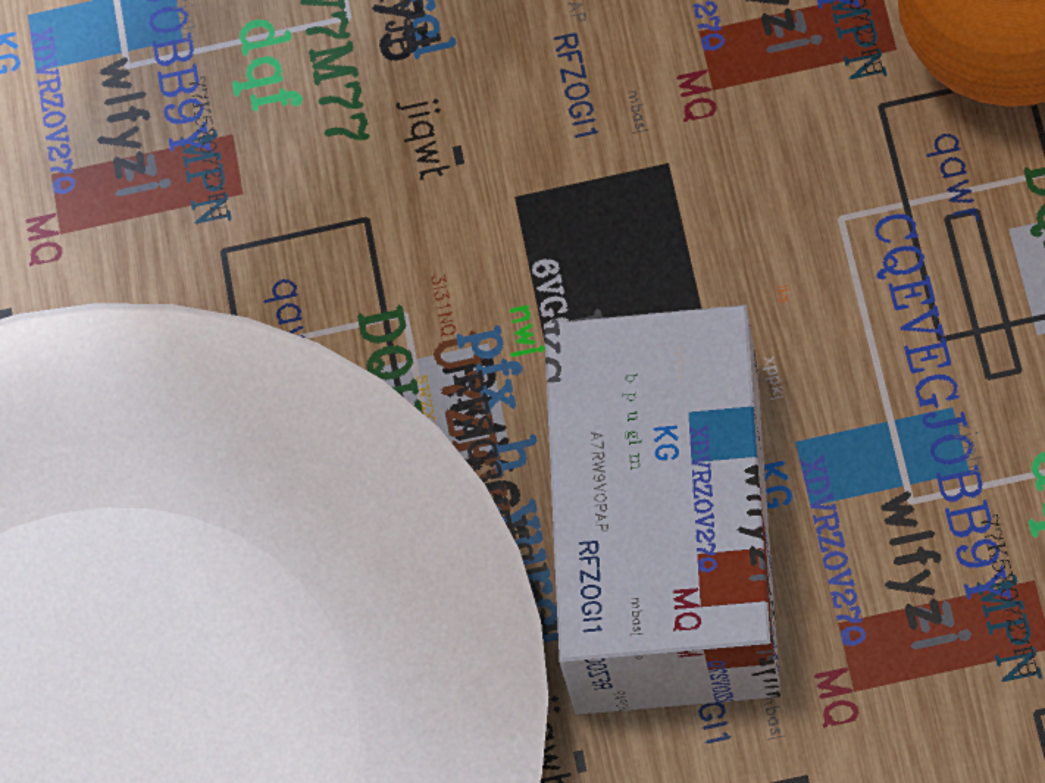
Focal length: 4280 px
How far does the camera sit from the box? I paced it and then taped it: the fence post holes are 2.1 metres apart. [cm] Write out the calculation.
Real size ≈ 5.7 cm
Edges: (553, 517), (766, 502)
Size in the image = √((766 - 553)² + (517 - 502)²) = 214 px
Distance from the camera = focal length · real size / size in the image = 4280 · 5.7 / 214 = 114.0 cm
